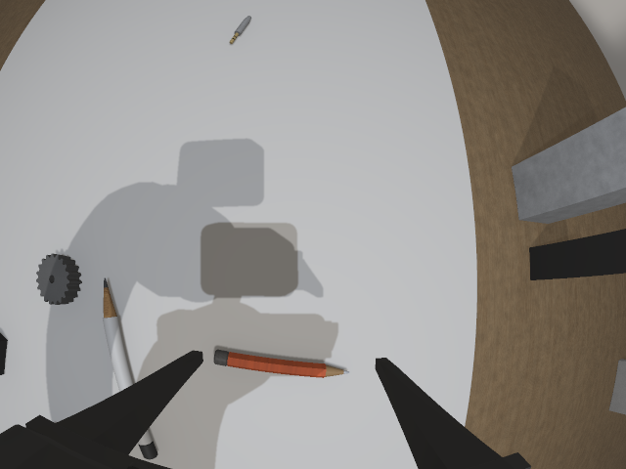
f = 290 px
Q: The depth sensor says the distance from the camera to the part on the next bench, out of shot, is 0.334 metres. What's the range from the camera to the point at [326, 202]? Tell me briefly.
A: Measured from the camera, the point at [326, 202] is 0.209 metres away.
